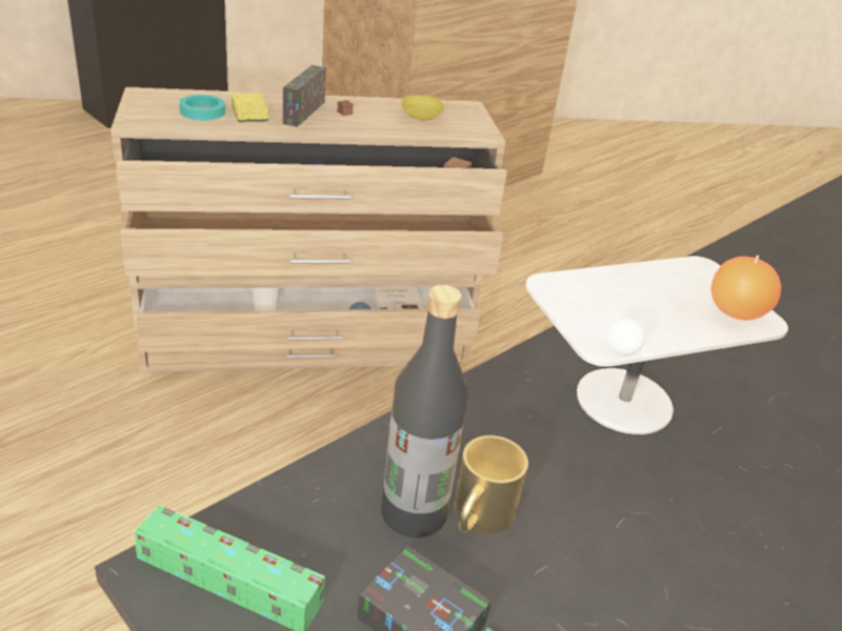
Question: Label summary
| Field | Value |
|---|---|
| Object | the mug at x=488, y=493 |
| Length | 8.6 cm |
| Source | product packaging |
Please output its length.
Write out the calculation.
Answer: True span = 8.6 cm (your figure)
Answer: 8.6 cm
